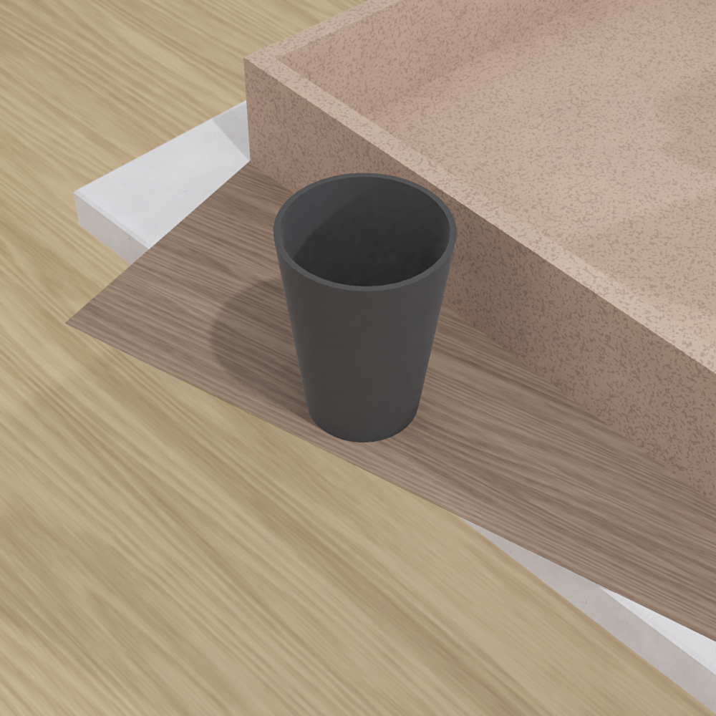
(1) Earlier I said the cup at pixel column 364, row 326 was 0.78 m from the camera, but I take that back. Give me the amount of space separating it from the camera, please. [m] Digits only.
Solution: 0.56
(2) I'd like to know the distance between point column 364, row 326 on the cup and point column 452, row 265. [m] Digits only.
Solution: 0.13
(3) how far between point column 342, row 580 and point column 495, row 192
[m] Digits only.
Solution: 0.69
